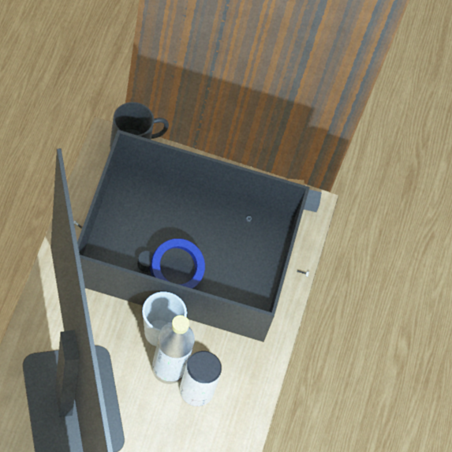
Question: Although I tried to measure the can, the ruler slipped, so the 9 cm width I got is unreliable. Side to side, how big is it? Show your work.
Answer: Distance ≈ 255.0 cm
Edges: (183, 372), (217, 384)
Span in the image = sqrt((217 - 183)^2 + (384 - 372)^2) = 36 px
Focal length ≈ 1380 px
Physical span = distance * span in the image / focal length = 255.0 * 36 / 1380 = 6.7 cm
